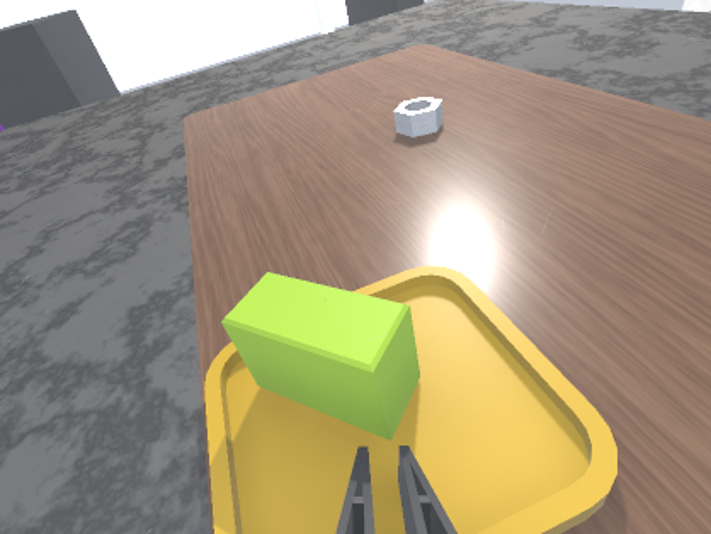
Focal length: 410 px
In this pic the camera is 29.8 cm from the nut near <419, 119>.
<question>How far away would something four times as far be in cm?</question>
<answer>119.2</answer>
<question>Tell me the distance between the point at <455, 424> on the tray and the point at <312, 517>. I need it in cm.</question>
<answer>5</answer>
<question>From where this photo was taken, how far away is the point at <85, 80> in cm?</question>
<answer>98.7</answer>
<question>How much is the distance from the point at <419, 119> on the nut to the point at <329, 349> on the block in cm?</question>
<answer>23.3</answer>
